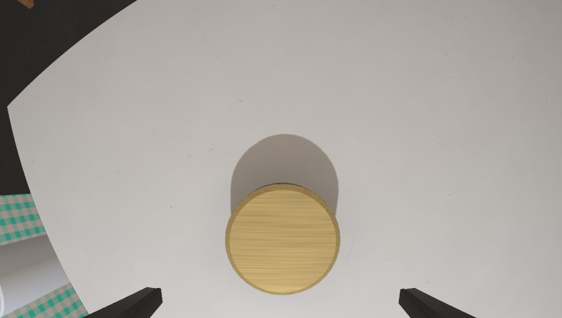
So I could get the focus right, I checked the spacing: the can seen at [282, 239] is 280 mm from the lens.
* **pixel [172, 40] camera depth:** 336 mm
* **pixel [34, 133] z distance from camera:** 328 mm
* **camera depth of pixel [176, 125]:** 331 mm
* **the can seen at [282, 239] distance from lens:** 280 mm
